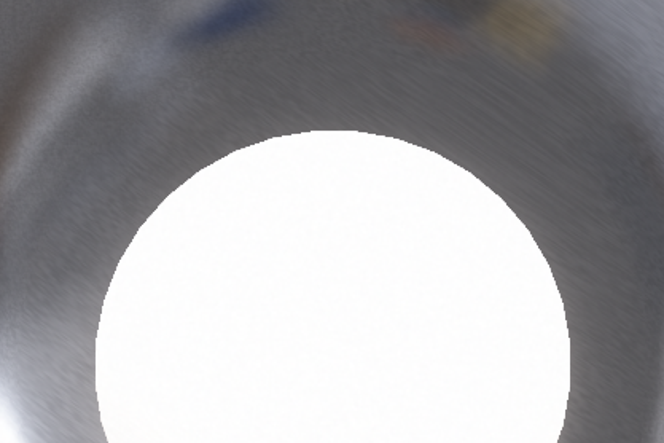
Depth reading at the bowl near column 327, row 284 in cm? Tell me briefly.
63.3 cm.
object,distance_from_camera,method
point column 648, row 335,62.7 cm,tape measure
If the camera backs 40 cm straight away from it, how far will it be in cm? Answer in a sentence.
Going by the figure you gave, it's 102.7 cm.
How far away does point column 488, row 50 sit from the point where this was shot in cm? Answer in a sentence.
The camera is 63.4 cm from point column 488, row 50.
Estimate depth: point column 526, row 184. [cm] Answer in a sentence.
The depth is 63.5 cm.
